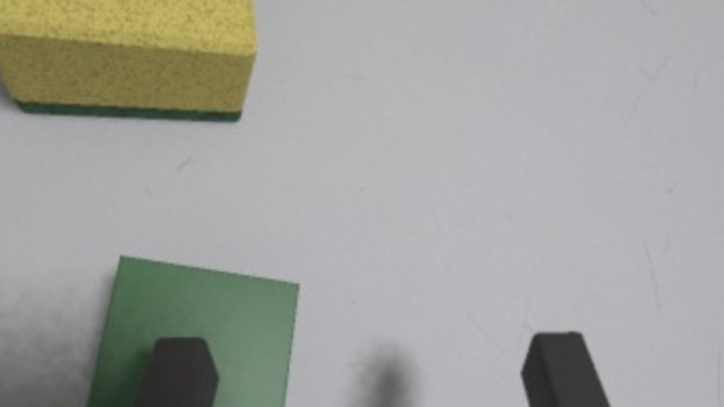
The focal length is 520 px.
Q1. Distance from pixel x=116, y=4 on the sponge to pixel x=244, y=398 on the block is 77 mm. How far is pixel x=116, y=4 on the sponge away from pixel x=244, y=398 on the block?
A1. 77 mm

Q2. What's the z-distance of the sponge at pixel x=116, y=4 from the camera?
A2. approx. 103 mm

